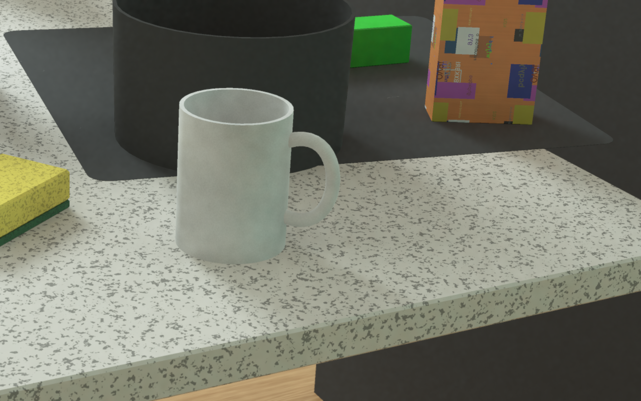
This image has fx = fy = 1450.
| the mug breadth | 4.4 in |
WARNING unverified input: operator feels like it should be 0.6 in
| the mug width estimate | 4.4 in |
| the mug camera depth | 38.4 in |
